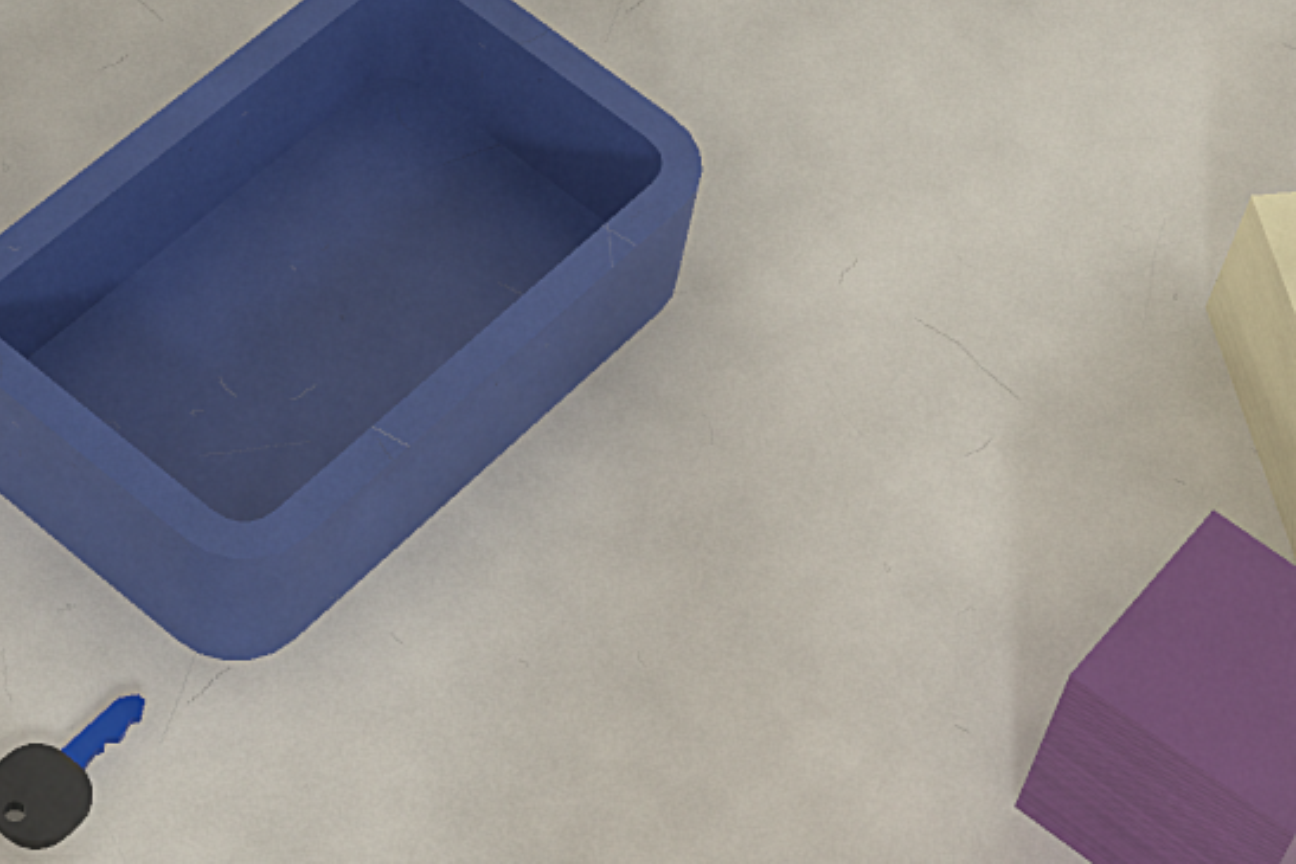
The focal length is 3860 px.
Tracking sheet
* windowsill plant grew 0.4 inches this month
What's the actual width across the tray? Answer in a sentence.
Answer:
I'd put it at 3.6 inches.
